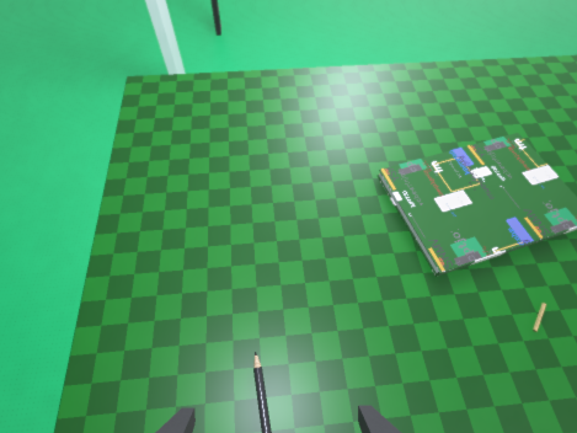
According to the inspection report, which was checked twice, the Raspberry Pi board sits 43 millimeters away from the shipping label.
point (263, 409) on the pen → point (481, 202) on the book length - 307 millimeters
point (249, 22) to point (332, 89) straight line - 1806 millimeters
